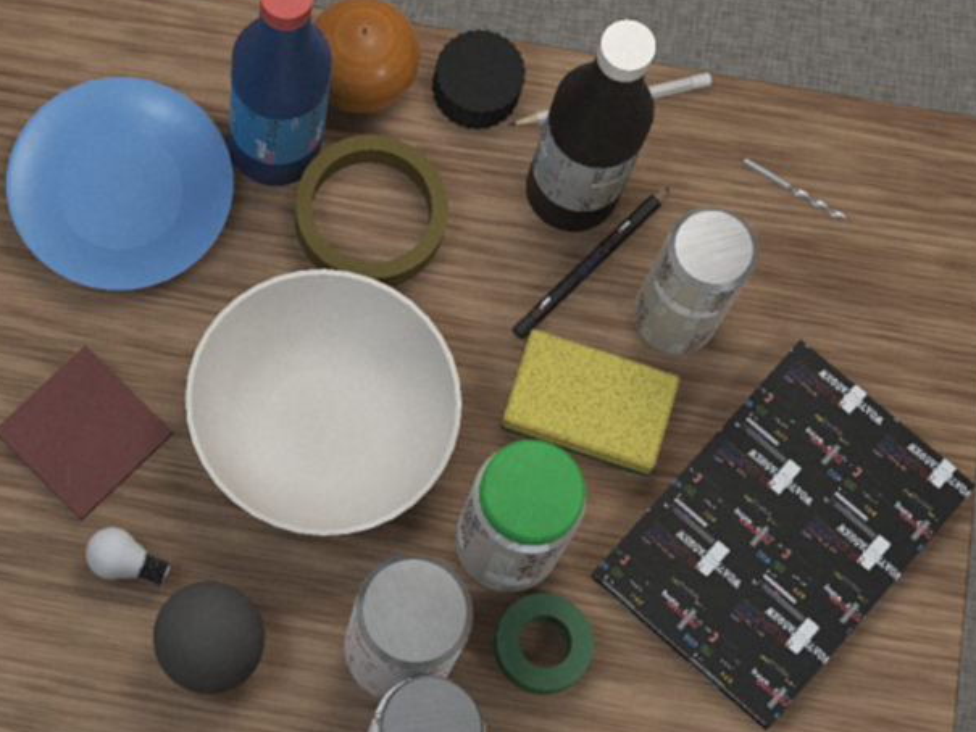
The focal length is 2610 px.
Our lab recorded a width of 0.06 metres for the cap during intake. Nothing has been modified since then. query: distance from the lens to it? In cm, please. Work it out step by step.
Real size = 6.0 cm (as stated)
Edge pixels: (435, 65), (520, 93)
Size in the image = √((520 − 435)² + (93 − 65)²) = 89 px
Distance = focal length × real size ÷ size in the image = 2610 × 6.0 ÷ 89 = 176.0 cm
